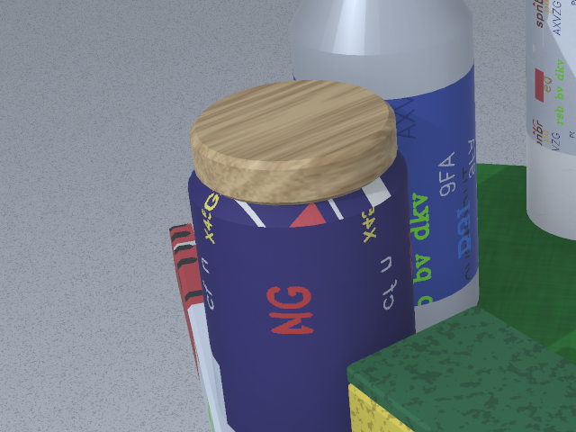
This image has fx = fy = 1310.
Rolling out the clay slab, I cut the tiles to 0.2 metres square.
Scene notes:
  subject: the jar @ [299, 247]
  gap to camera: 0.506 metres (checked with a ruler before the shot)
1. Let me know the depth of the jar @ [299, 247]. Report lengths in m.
The distance from the camera to the jar @ [299, 247] is 0.506 metres.
